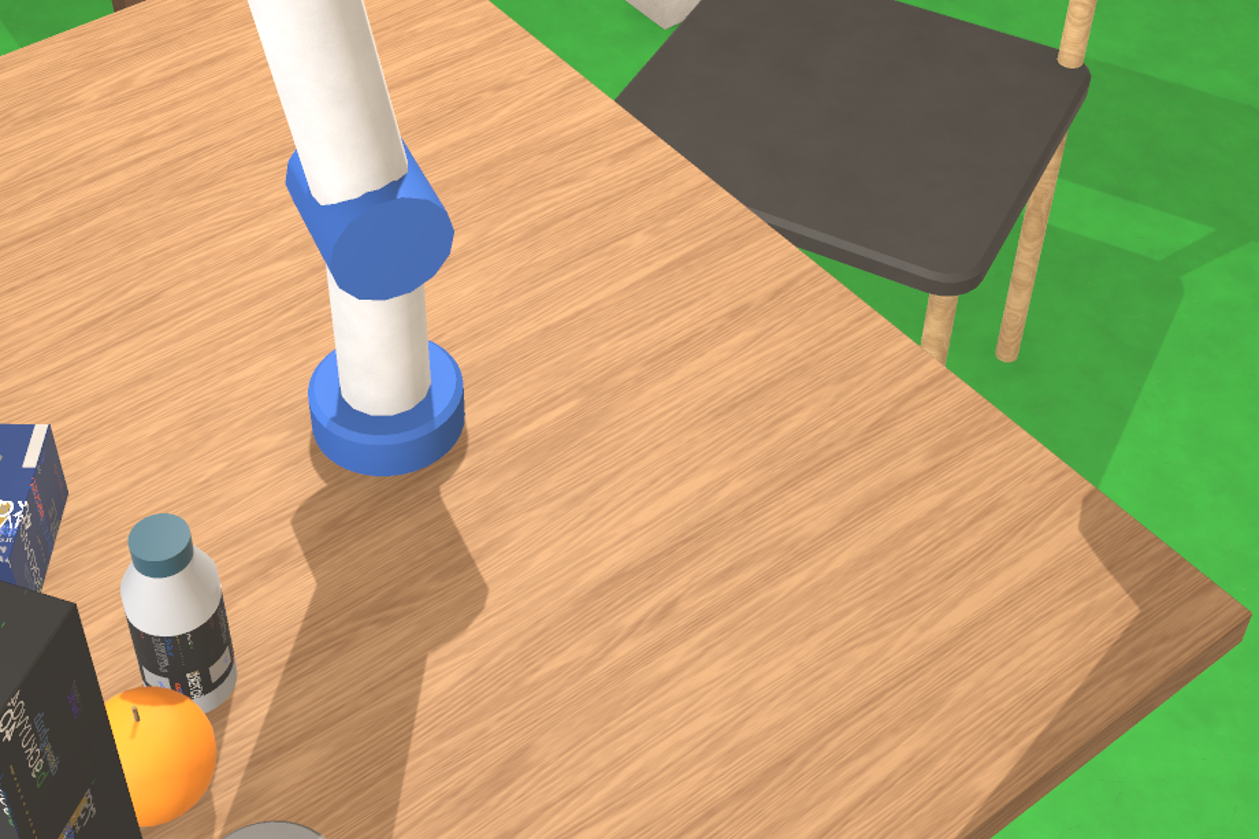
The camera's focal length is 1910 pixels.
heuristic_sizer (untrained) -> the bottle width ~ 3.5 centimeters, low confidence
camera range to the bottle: 93.9 centimeters
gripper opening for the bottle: 4.7 centimeters
